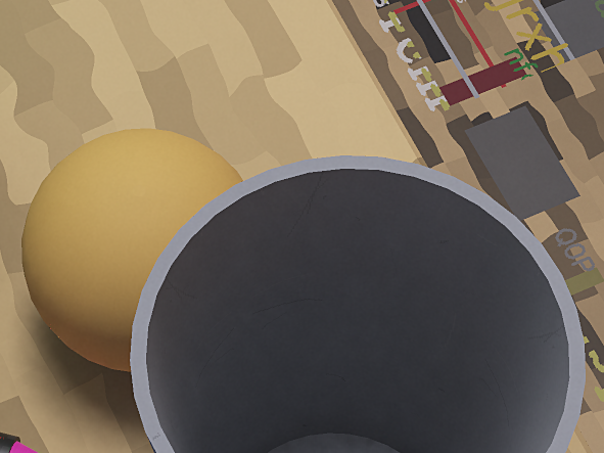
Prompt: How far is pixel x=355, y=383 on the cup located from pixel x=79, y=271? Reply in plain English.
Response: The Euclidean distance from pixel x=355, y=383 on the cup to pixel x=79, y=271 measures 6.8cm.

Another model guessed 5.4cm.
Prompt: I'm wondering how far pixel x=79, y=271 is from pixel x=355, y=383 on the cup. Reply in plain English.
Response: The Euclidean distance from pixel x=355, y=383 on the cup to pixel x=79, y=271 measures 6.8cm.

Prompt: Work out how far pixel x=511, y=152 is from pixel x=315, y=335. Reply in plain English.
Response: The straight-line distance between pixel x=511, y=152 and pixel x=315, y=335 is 97.1cm.

